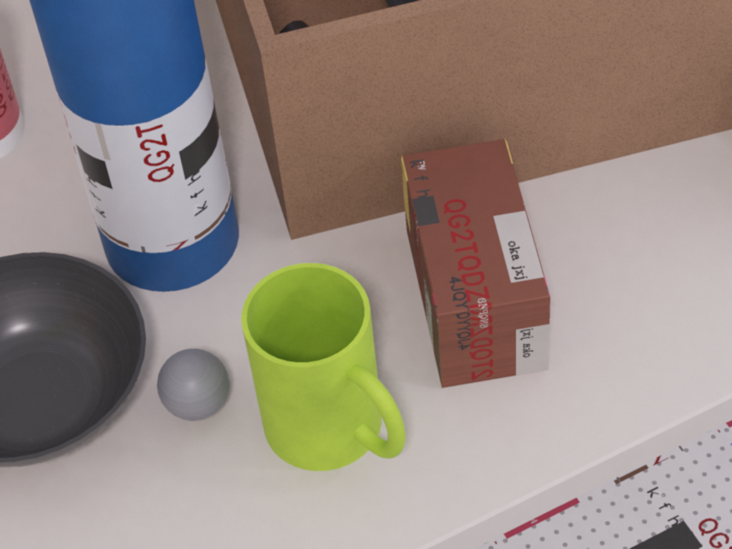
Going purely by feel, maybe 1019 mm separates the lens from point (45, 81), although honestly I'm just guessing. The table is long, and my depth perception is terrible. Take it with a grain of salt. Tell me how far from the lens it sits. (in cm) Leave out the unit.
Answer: 123
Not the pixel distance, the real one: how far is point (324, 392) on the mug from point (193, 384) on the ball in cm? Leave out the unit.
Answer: 9.7
